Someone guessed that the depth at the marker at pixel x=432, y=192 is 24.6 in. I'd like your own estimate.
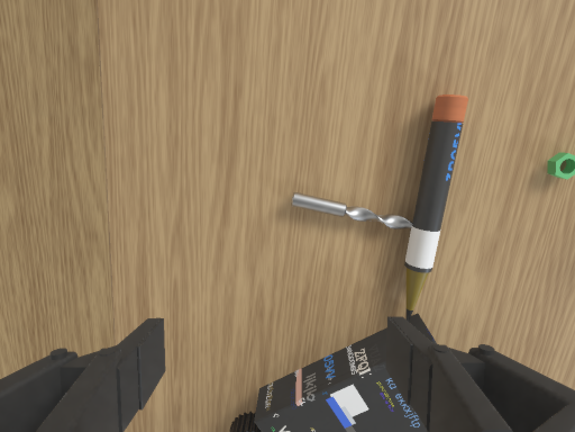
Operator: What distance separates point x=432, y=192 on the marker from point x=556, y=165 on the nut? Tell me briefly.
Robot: ~2.8 in
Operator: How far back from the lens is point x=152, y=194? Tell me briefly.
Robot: Approximately 8.1 in.
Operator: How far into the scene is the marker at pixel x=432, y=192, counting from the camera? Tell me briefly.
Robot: I'd say 7.2 in.
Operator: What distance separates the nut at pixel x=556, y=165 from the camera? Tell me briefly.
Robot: About 7.3 in from the camera.
